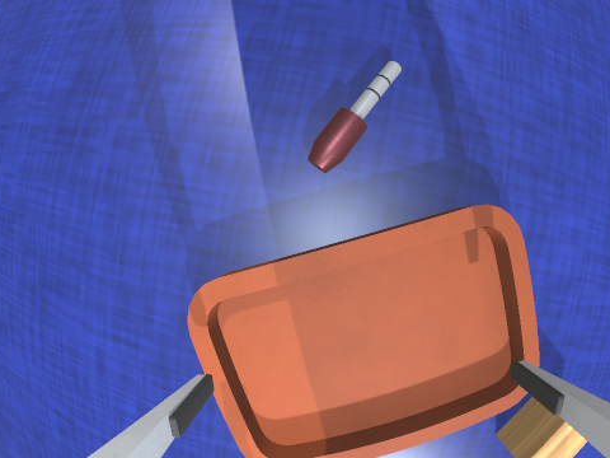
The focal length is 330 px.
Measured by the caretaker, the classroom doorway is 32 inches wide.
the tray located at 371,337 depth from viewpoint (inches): 5
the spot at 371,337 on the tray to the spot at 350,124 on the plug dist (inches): 3
